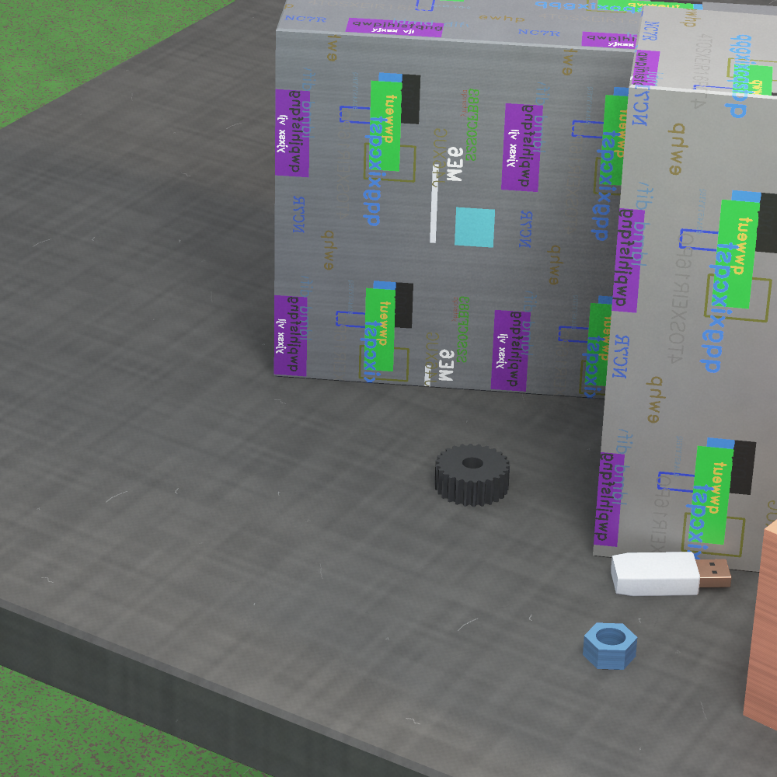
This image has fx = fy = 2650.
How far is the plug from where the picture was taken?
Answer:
Around 95.5 centimeters.
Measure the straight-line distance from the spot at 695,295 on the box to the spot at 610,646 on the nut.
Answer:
Around 12.5 centimeters.
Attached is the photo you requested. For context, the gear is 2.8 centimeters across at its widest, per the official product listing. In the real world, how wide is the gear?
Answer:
2.8 centimeters.
